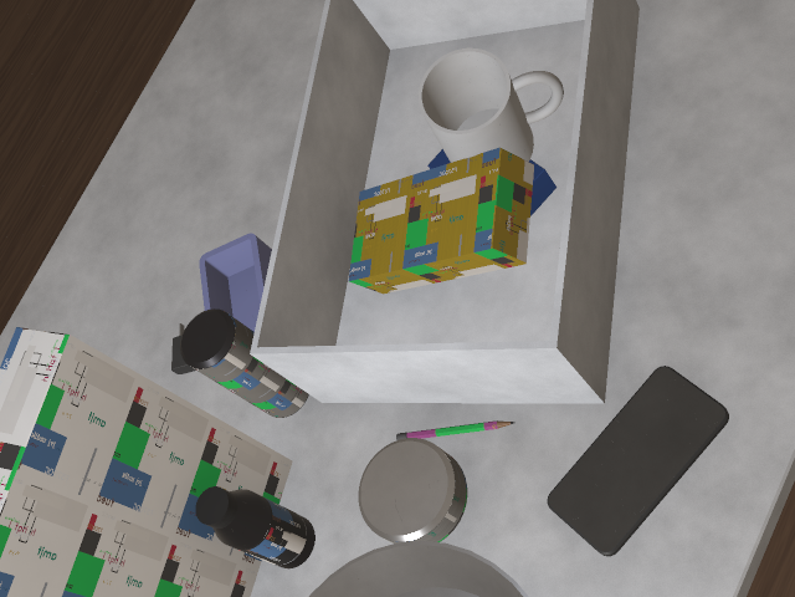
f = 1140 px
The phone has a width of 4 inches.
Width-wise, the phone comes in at 4 inches.
